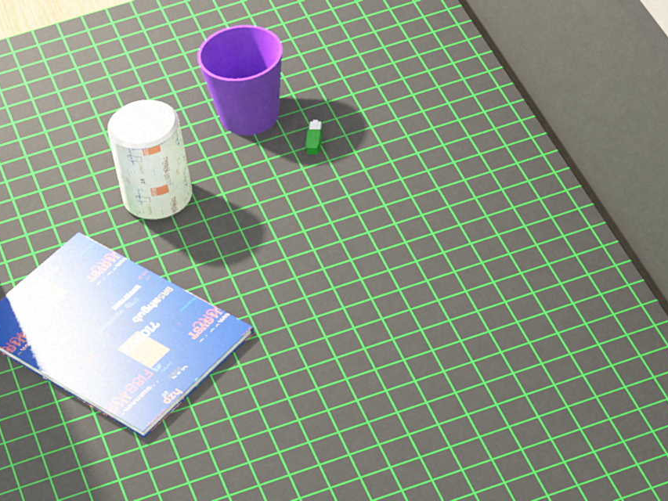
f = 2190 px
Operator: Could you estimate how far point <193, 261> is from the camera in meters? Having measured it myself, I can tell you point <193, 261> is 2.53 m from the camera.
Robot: 2.53 m from the camera.
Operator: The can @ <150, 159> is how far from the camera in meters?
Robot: It's 2.51 m away.
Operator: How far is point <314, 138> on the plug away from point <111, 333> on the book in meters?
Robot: Straight line: 0.37 m.
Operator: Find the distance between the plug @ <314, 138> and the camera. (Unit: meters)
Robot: The camera is 2.64 m from the plug @ <314, 138>.
